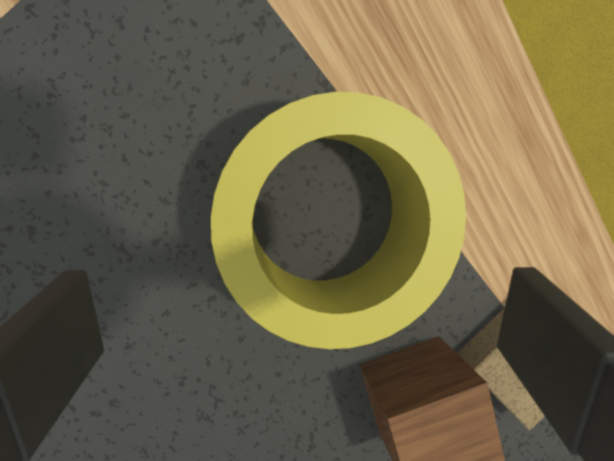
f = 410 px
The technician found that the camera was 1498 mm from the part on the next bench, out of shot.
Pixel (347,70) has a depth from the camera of 206 mm.
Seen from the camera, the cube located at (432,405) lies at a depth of 190 mm.
